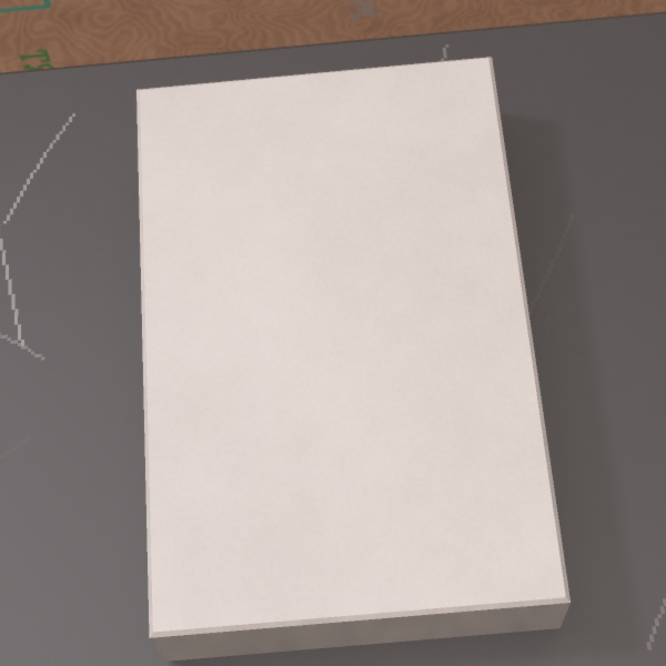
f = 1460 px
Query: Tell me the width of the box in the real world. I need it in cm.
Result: 7.3 centimeters
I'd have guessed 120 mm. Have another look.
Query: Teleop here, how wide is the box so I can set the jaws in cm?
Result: 7.3 centimeters
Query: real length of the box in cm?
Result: 11.5 centimeters
